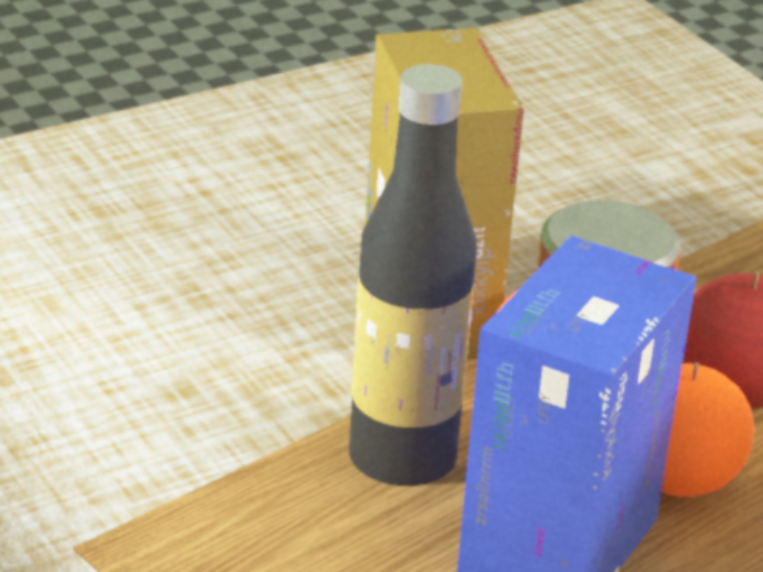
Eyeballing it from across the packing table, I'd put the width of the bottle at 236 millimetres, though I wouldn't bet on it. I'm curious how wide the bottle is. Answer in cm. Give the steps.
Distance ≈ 114.9 cm
Opposite edges: (360, 270), (474, 280)
Size in the image = √((474 - 360)² + (280 - 270)²) = 114 px
Focal length ≈ 2250 px
Actual size = distance × size in the image / focal length = 114.9 × 114 / 2250 = 5.8 cm
